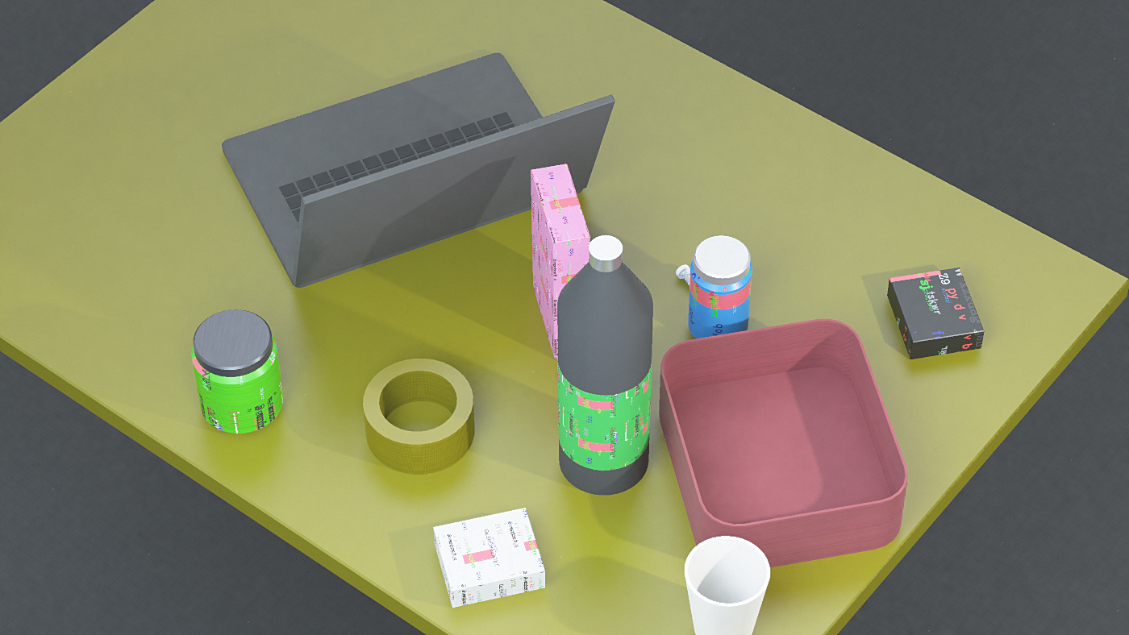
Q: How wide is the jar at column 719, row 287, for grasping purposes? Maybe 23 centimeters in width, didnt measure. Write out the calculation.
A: Depth ~ 277.3 cm
Edge pixels: (689, 285), (750, 289)
Apparent size = sqrt((750 - 689)**2 + (289 - 285)**2) = 61 px
Focal length ~ 2800 px
True size = depth * apparent size / focal length = 277.3 * 61 / 2800 = 6.0 cm
